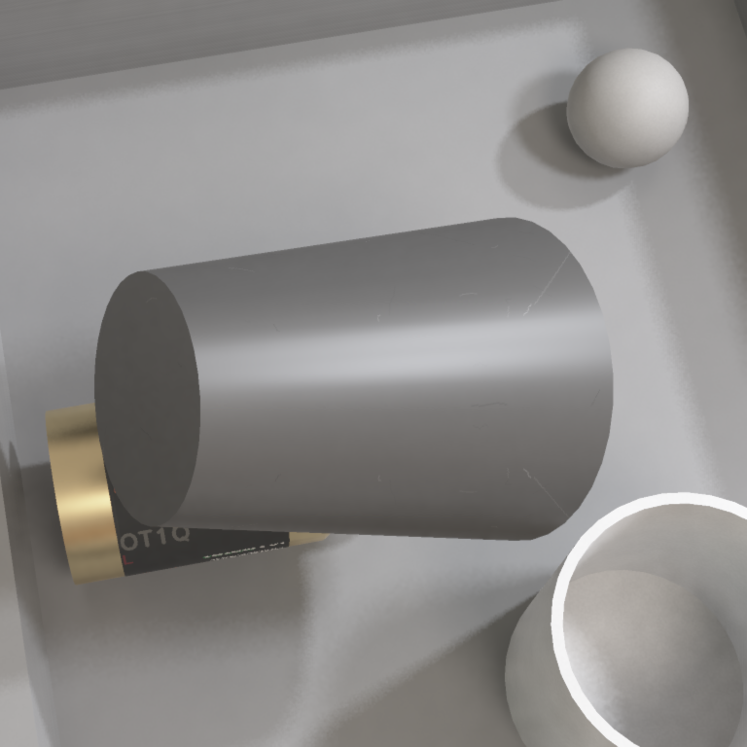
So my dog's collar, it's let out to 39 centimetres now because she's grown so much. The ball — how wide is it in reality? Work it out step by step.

Depth ≈ 54.0 cm
Edge pixels: (567, 107), (688, 107)
Size in the image = 688 - 567 = 121 px
Focal length ≈ 1640 px
Physical size = depth * size in the image / focal length = 54.0 * 121 / 1640 = 4.0 cm
